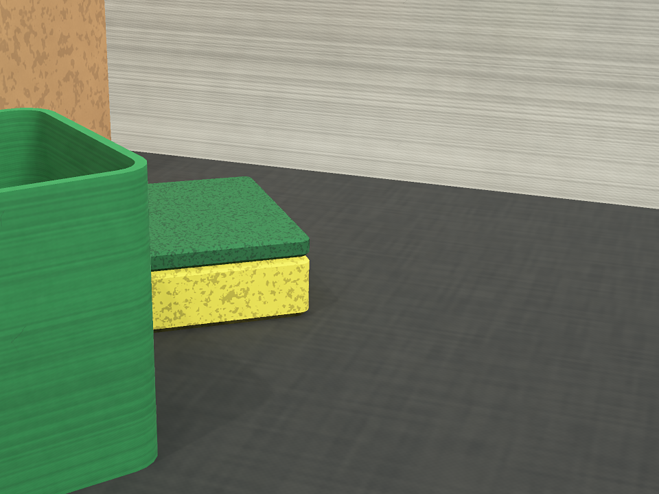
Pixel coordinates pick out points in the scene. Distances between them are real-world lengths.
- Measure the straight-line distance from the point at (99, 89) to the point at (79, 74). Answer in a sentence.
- The straight-line distance between the point at (99, 89) and the point at (79, 74) is 20 mm.
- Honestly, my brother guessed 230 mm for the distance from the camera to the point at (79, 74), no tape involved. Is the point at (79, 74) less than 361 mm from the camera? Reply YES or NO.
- NO
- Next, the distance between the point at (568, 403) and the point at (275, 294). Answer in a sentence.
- From the point at (568, 403) to the point at (275, 294) it is 91 mm.
